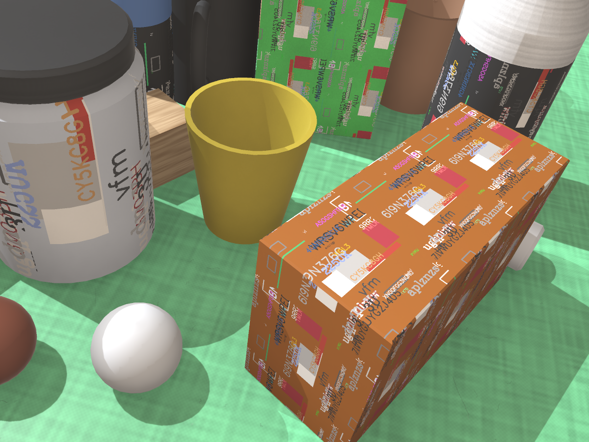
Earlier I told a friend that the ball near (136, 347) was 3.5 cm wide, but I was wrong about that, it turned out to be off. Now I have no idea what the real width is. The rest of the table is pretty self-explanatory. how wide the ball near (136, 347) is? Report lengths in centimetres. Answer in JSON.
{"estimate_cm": 3.8}
